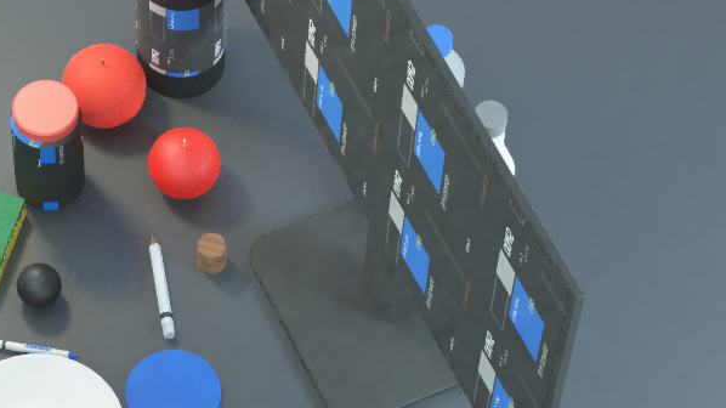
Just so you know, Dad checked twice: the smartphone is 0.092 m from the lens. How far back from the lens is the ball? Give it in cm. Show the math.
Actual size: about 4.1 cm
Edge pixels: (17, 285), (61, 285)
Apparent size = 61 - 17 = 44 px
Focal length: about 3040 px
Depth = focal length * actual size / apparent size = 3040 * 4.1 / 44 = 283.3 cm
